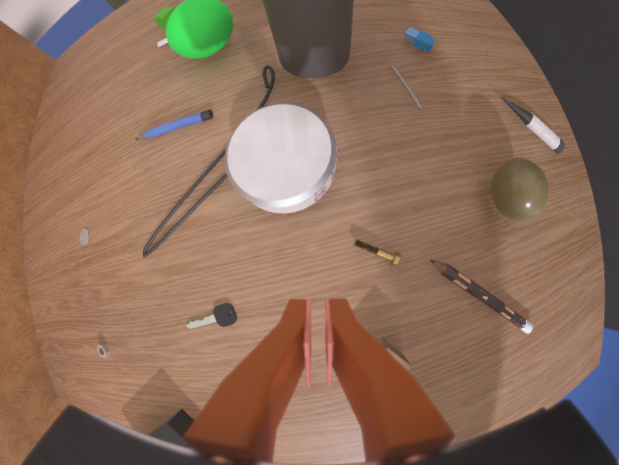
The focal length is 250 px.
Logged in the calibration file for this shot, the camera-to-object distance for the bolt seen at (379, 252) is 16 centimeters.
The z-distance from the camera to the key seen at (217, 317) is 17 centimeters.
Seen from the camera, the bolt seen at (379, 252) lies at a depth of 16 centimeters.
